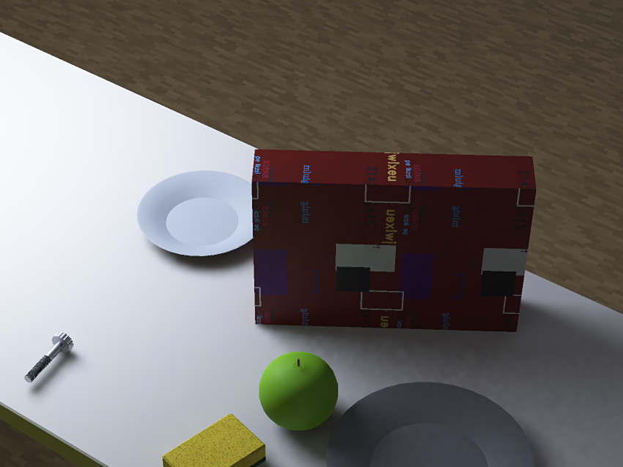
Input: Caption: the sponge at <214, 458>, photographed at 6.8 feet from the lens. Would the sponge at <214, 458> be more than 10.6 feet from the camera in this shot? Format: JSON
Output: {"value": false}
